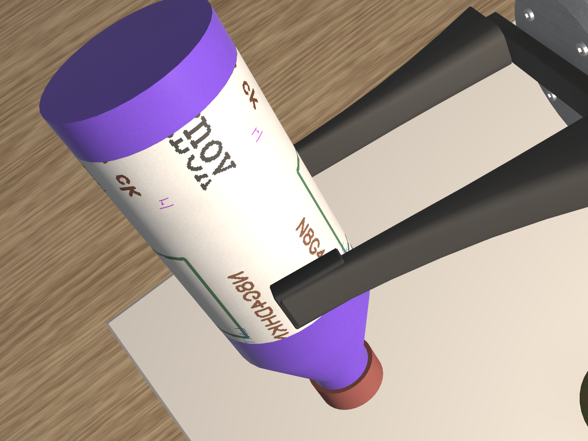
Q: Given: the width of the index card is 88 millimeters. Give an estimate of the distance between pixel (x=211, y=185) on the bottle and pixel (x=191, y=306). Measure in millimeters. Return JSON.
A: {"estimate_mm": 327}
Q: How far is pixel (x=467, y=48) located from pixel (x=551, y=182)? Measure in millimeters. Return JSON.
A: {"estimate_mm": 88}
